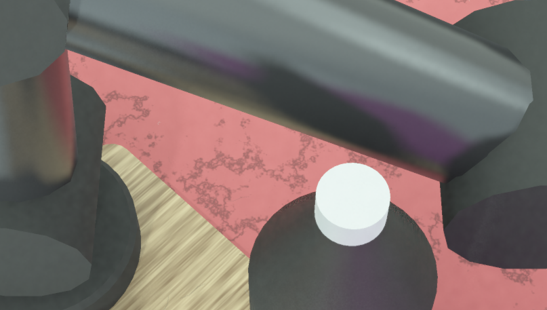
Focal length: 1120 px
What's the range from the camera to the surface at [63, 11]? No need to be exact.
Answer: 0.45 meters
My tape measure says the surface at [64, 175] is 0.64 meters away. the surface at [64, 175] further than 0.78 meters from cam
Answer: No
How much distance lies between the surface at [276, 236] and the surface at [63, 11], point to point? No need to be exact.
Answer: 0.14 meters
